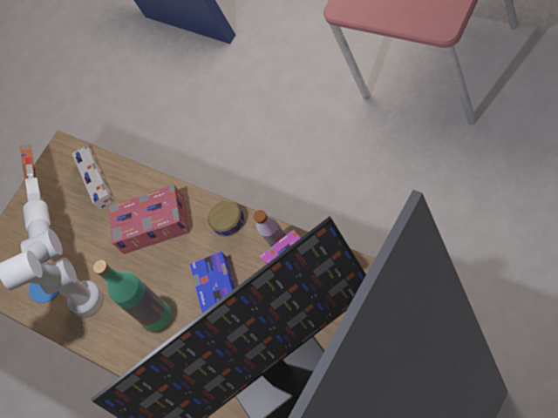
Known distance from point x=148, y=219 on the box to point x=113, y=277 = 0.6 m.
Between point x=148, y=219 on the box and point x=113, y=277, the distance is 0.6 m.
